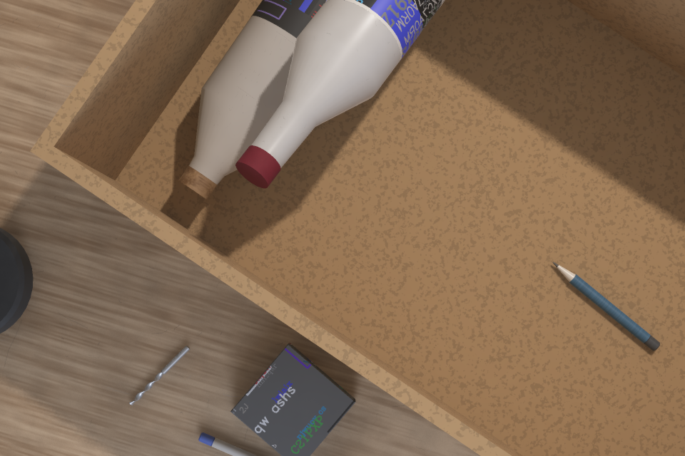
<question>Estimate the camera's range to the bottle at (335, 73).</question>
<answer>Approximately 83.2 centimetres</answer>
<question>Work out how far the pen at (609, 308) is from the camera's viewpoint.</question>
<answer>Approximately 99.3 centimetres</answer>
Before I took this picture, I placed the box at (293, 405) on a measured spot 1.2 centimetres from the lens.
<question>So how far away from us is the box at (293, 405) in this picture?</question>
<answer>Roughly 97 centimetres. The 1.2 centimetres figure must have the wrong number or unit.</answer>
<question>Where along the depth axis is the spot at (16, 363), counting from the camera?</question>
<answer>Approximately 100.2 centimetres</answer>
